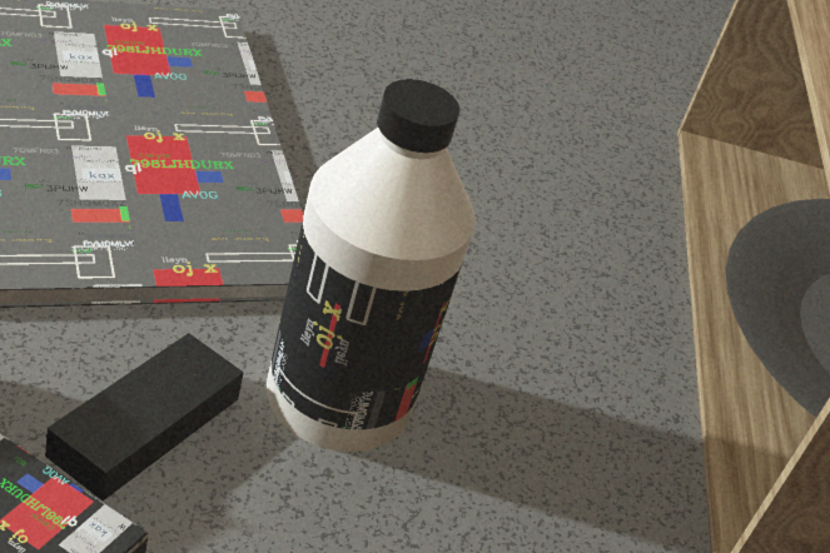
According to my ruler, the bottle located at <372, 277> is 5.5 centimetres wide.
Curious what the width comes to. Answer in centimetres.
5.5 centimetres

